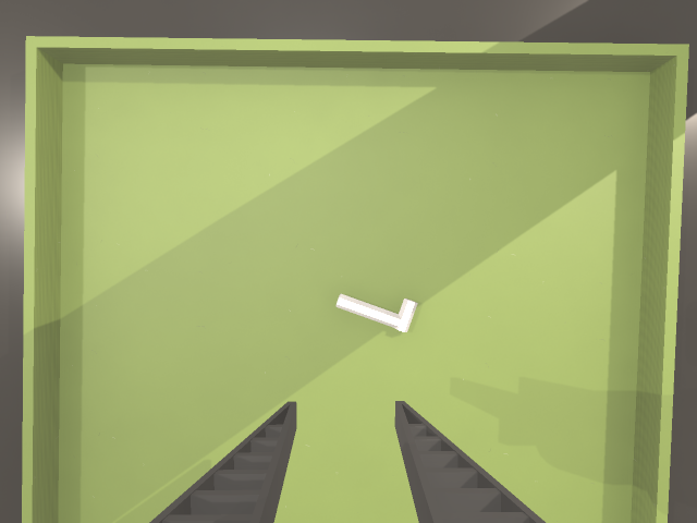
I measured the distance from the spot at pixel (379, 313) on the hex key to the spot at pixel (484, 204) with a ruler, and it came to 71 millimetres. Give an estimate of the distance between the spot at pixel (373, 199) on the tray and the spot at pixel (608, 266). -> Straight line: 114 millimetres.
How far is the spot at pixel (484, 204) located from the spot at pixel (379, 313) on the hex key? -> 71 millimetres
